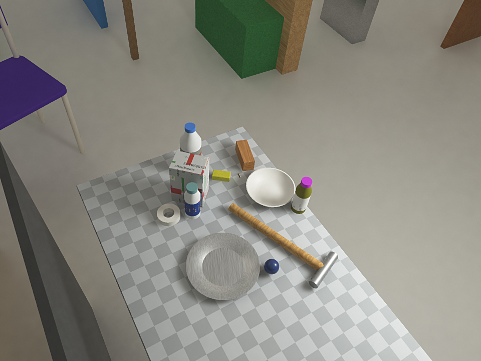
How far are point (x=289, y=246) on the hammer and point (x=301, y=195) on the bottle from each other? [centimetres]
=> Around 14.4 centimeters
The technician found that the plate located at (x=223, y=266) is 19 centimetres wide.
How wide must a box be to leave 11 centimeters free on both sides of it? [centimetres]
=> 41 centimeters
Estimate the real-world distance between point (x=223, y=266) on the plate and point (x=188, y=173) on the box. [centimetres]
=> Around 25.9 centimeters
